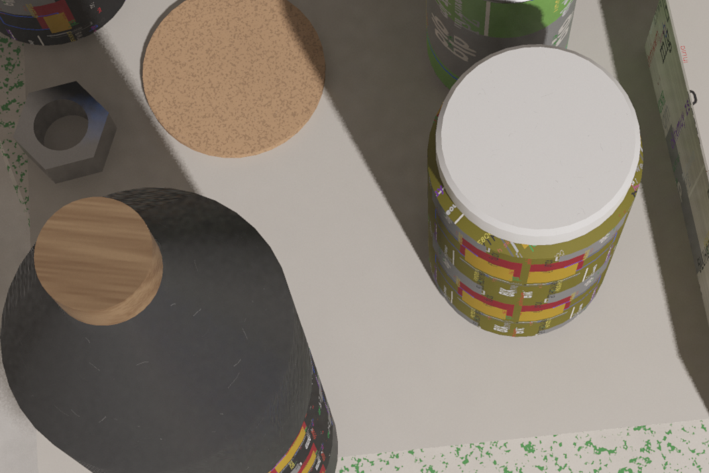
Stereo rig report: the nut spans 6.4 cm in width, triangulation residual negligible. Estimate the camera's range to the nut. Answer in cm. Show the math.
Actual size ≈ 6.4 cm (as stated)
Edge pixels: (28, 94), (102, 169)
Apparent size = √((102 - 28)² + (169 - 94)²) = 105 px
Focal length ≈ 1590 px
Depth = focal length × actual size / apparent size = 1590 × 6.4 / 105 = 96.9 cm
